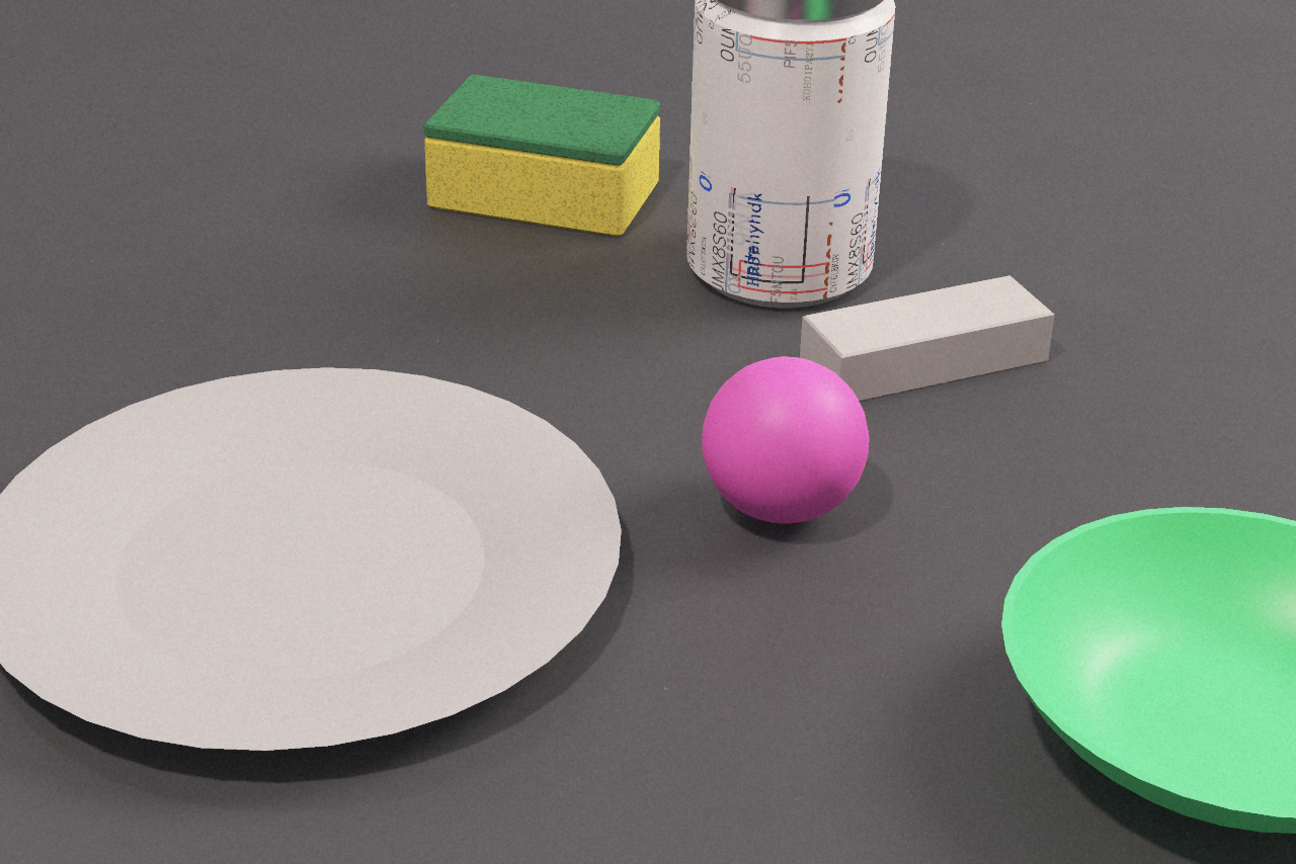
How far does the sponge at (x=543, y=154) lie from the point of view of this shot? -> 88.3 cm
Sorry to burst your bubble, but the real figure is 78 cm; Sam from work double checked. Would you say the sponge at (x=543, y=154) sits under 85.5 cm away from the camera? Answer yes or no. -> Yes
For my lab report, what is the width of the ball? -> 4.9 cm
